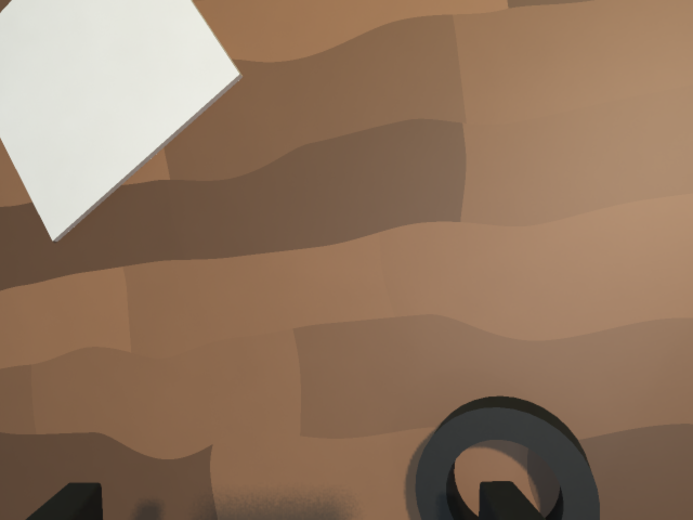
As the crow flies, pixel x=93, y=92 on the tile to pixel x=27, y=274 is 8.6 cm.
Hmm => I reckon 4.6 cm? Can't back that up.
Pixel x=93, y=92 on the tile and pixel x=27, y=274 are 8.6 cm apart.
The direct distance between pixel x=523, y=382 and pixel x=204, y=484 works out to 12.4 cm.
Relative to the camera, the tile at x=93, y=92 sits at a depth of 23.4 cm.
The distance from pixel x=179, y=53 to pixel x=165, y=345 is 11.7 cm.
